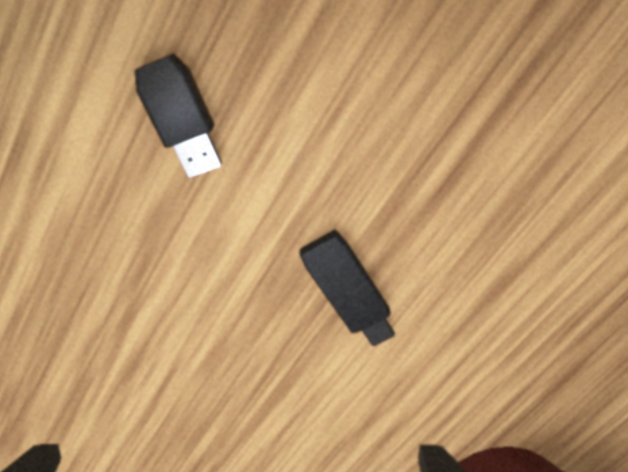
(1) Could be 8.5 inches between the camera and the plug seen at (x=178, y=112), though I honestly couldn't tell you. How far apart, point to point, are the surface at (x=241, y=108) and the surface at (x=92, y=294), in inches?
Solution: 3.7 inches
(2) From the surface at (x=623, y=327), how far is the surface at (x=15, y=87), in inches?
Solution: 9.5 inches
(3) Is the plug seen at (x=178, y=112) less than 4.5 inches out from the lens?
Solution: nope
